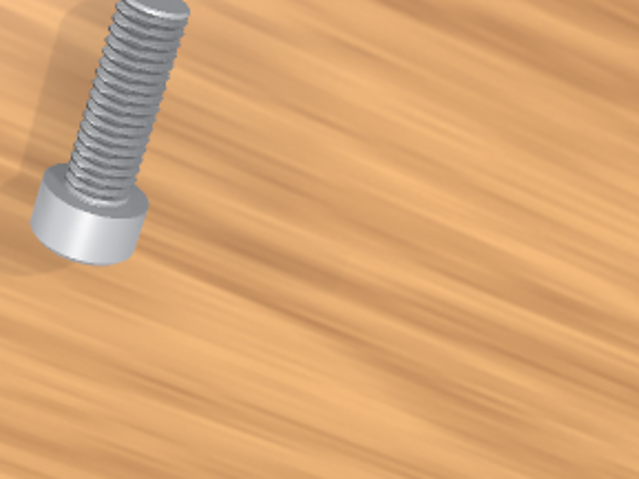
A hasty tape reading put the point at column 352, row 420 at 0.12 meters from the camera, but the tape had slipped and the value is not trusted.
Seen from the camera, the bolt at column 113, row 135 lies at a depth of 0.151 meters.
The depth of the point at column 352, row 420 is 0.183 meters.
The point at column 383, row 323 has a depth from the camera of 0.176 meters.
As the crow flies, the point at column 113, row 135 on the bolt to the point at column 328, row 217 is 0.031 meters.
